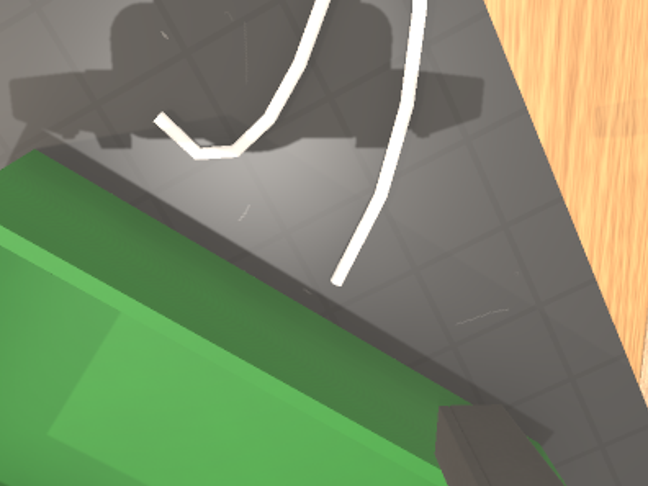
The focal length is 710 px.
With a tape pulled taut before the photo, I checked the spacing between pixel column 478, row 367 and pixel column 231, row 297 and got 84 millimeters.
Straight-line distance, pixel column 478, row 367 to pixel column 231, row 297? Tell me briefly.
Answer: I get 84 millimeters.
